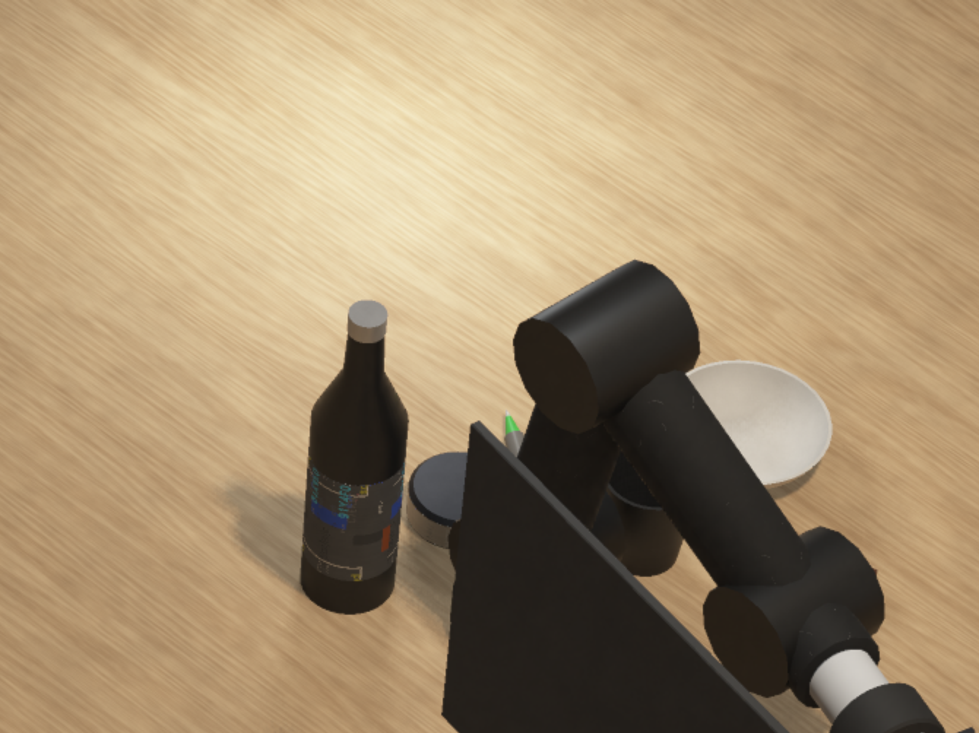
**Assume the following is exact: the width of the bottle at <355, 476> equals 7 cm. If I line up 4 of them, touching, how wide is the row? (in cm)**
28

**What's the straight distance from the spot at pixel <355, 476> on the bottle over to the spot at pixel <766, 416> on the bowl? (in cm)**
42

